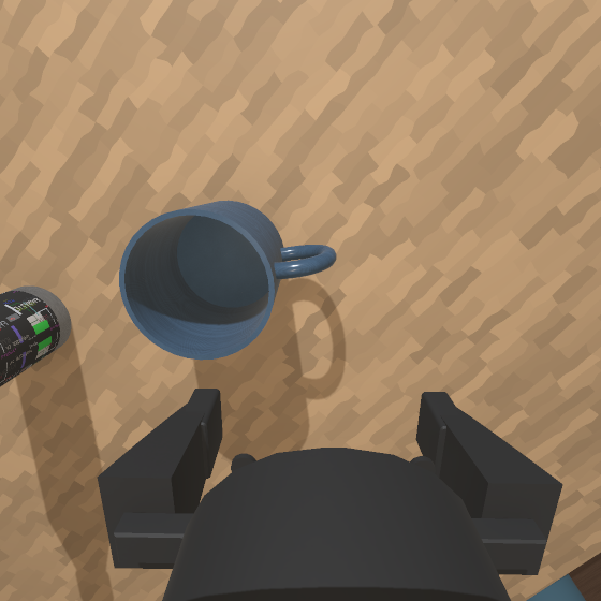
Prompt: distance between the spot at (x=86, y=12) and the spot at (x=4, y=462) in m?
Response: 0.38

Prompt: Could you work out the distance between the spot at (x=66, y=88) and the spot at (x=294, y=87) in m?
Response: 0.16

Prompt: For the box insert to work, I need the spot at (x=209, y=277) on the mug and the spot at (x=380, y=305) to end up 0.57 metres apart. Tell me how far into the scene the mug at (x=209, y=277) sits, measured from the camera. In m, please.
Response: 0.3

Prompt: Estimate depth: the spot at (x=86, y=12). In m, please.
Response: 0.25

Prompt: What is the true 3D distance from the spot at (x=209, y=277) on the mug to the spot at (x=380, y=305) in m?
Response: 0.14

